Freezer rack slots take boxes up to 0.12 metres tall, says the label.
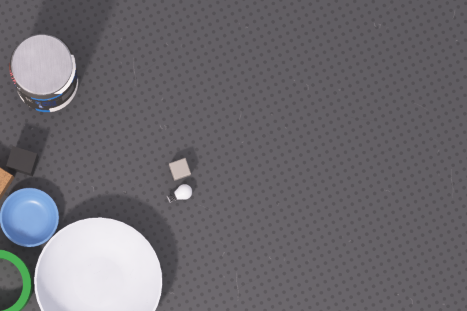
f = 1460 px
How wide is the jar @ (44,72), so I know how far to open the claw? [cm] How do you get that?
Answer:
Distance: about 195.0 cm
Opposite edges: (14, 82), (74, 62)
Apparent span = sqrt((74 - 14)^2 + (82 - 62)^2) = 63 px
Actual span = distance * apparent span / focal length = 195.0 * 63 / 1460 = 8.4 cm
